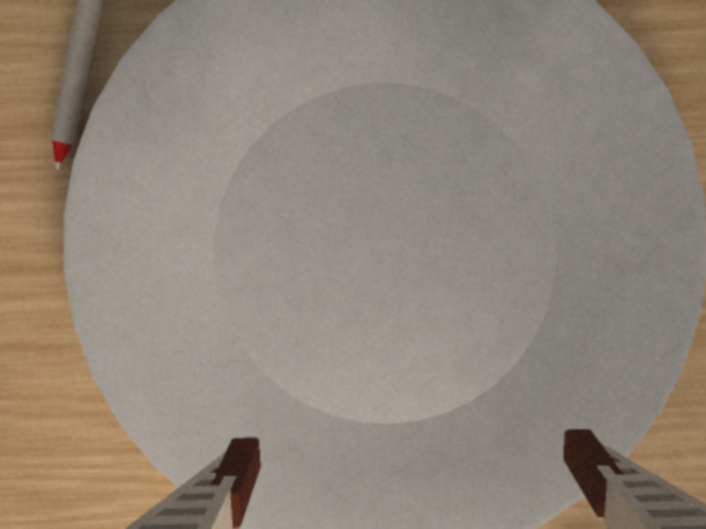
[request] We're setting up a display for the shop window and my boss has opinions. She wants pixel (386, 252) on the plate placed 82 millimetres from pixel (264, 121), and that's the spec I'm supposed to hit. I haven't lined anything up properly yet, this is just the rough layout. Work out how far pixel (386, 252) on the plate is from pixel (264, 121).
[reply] 74 millimetres
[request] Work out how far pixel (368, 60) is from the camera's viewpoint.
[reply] 239 millimetres
